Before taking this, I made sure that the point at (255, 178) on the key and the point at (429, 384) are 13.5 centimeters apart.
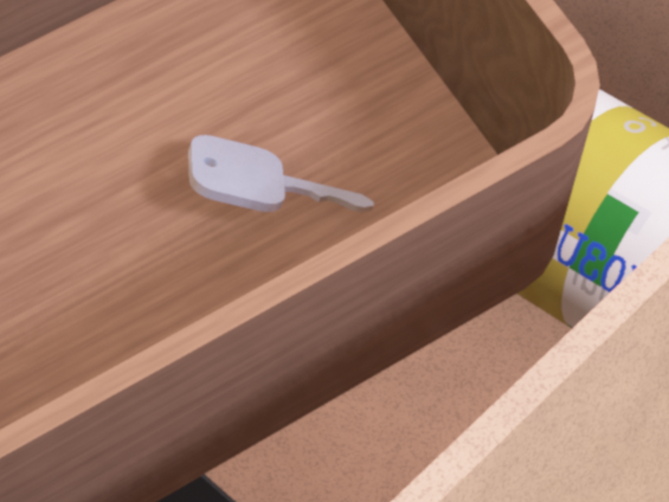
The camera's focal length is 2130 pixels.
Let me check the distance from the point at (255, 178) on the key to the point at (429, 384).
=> Straight line: 13.5 centimeters.
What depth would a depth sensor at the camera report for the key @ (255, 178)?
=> 62.9 centimeters from the camera.
